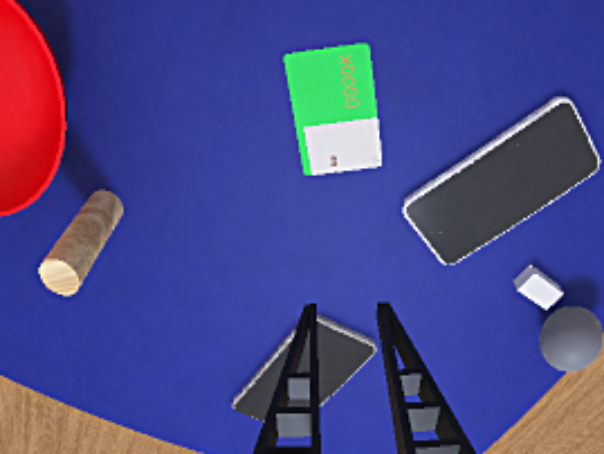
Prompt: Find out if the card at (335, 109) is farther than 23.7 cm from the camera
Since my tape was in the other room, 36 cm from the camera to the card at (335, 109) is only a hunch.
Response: Yes.

